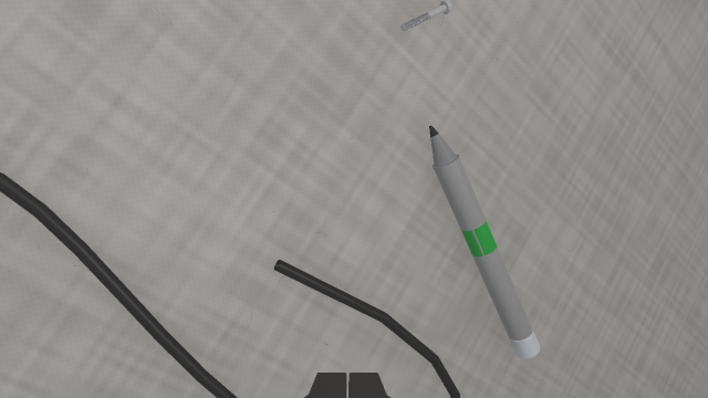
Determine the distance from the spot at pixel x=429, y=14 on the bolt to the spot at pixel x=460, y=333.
146 millimeters
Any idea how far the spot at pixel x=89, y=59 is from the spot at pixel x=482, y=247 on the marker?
169 millimeters
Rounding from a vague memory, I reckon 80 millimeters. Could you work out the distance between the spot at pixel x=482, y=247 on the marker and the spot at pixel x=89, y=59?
169 millimeters
